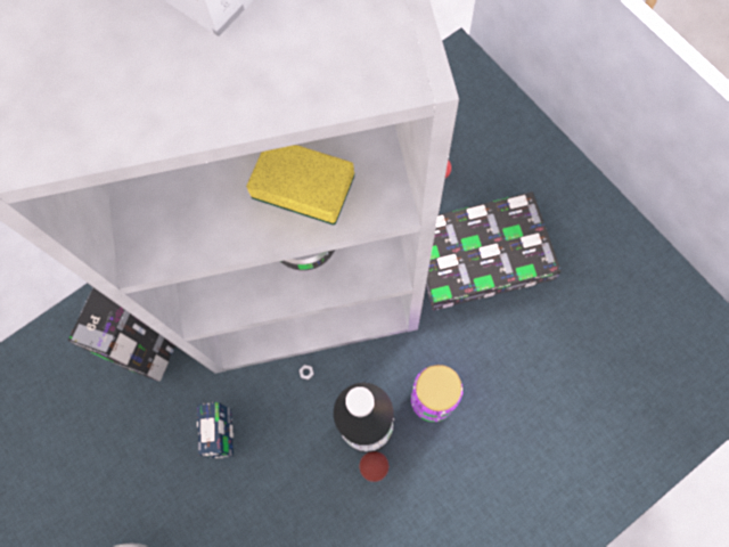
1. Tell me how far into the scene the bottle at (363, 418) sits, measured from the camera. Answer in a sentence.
The depth of the bottle at (363, 418) is 80.5cm.
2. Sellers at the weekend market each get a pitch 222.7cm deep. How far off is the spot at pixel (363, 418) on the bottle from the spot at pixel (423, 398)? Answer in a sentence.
The Euclidean distance from the spot at pixel (363, 418) on the bottle to the spot at pixel (423, 398) measures 15.4cm.
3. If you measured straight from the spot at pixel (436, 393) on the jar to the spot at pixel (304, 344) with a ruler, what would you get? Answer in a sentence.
As the crow flies, the spot at pixel (436, 393) on the jar to the spot at pixel (304, 344) is 24.2cm.
